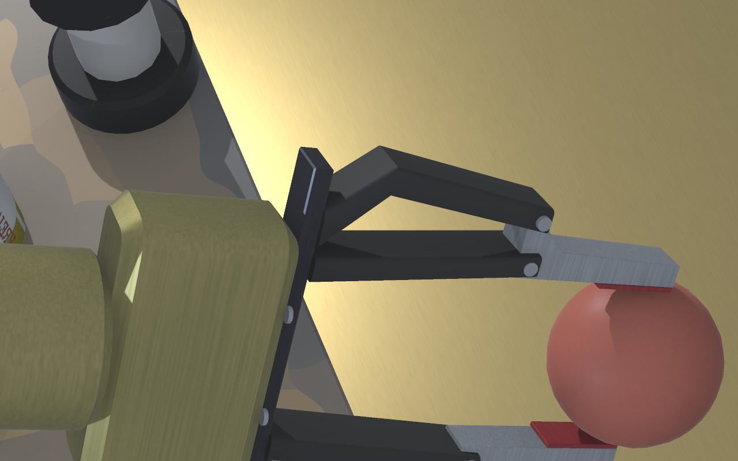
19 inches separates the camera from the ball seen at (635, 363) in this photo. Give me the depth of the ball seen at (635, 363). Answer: 19 inches
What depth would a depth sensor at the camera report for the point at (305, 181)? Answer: Roughly 17 inches
